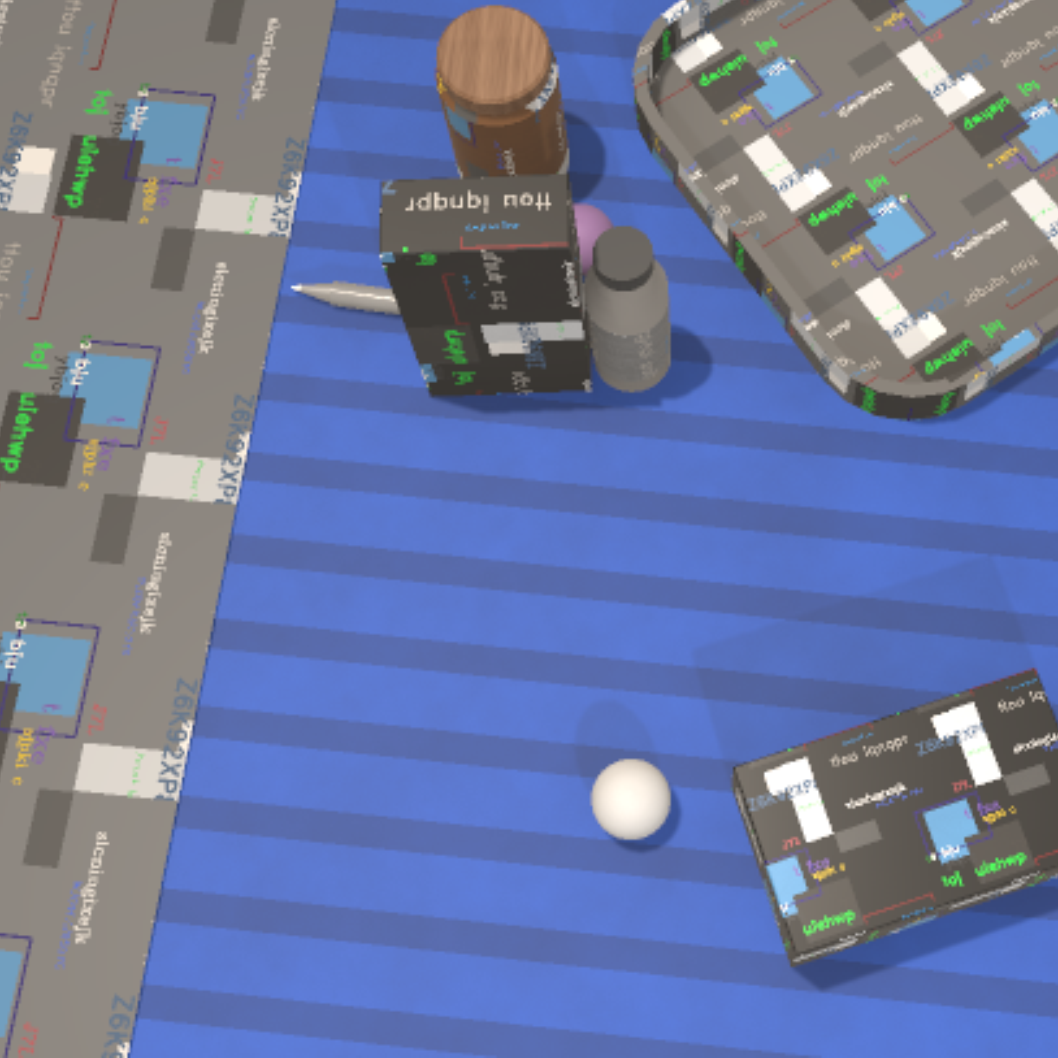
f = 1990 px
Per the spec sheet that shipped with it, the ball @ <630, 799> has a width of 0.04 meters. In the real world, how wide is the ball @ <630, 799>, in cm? 4
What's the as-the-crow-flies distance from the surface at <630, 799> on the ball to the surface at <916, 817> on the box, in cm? 15.1
